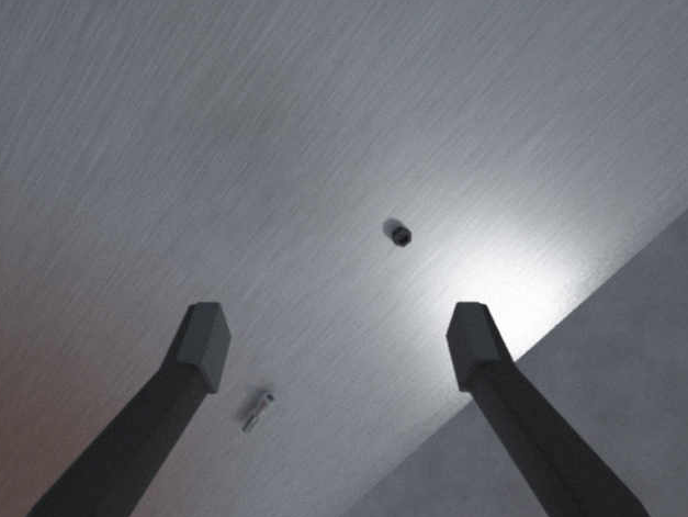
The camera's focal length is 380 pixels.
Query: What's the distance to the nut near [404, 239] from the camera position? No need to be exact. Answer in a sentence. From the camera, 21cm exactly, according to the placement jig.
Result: I'll go with the given 21cm.
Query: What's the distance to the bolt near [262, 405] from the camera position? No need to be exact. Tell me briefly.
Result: Depth: 24cm.
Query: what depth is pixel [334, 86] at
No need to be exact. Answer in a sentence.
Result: It's 17cm away.
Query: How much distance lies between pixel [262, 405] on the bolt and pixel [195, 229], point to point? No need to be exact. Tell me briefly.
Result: Straight line: 12cm.
